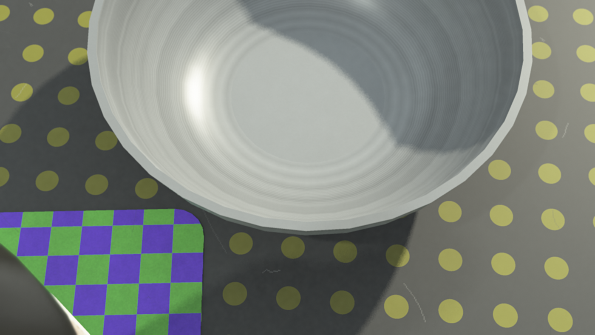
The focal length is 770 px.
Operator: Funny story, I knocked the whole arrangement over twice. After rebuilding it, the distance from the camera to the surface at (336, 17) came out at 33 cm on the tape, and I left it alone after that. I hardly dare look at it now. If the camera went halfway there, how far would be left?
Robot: 16.5 cm.
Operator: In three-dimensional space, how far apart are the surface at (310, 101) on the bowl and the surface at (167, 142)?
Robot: Approximately 6.2 cm.
